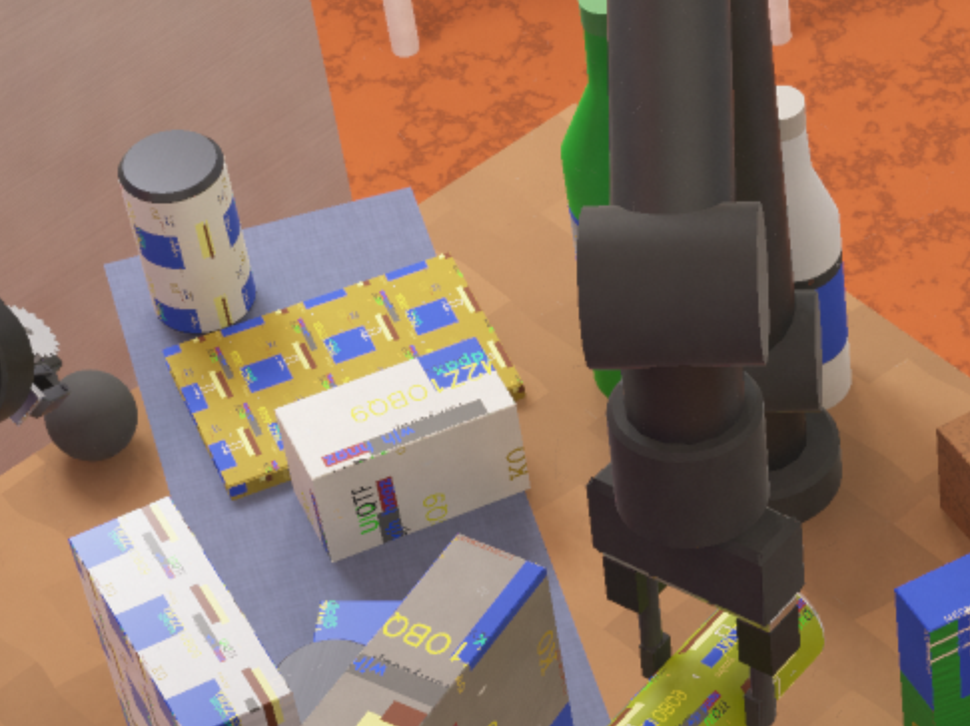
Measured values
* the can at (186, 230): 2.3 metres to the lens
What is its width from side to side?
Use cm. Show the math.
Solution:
Depth = 230.0 cm, as given
Edge pixels: (136, 244), (239, 218)
Apparent span = √((239 - 136)² + (244 - 218)²) = 106 px
Focal length ≈ 3740 px
Real span = depth × apparent span / focal length = 230.0 × 106 / 3740 = 6.5 cm
